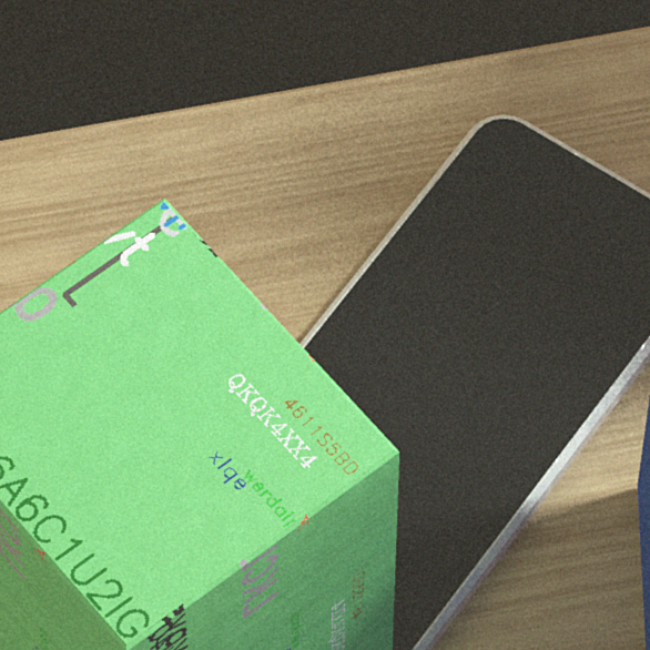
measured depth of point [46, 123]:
2.206m
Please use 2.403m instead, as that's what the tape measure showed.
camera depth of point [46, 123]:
2.403m
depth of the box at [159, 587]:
0.921m
